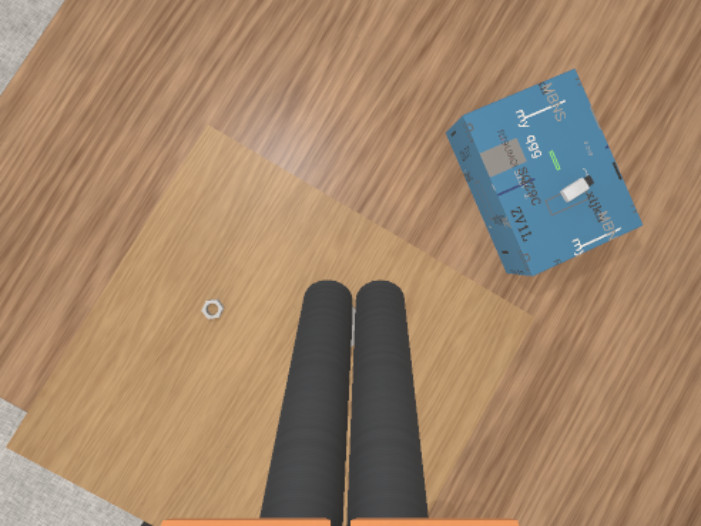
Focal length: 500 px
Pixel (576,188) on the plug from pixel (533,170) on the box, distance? I get 3.8 centimetres.
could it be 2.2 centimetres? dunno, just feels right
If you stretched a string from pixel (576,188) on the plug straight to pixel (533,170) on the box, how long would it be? The distance is about 3.8 centimetres.
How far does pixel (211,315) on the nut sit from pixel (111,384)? I'd say 10.6 centimetres.
